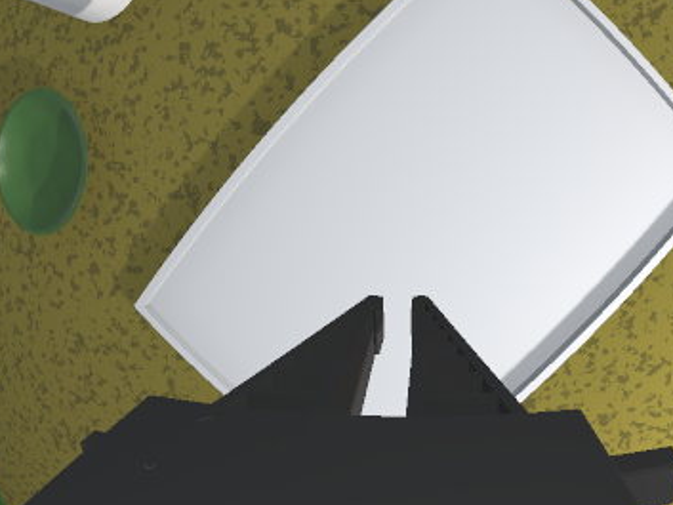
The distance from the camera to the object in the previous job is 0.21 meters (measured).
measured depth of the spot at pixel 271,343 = 0.286 meters
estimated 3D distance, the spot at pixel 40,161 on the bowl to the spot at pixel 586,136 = 0.353 meters
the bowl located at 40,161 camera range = 0.294 meters
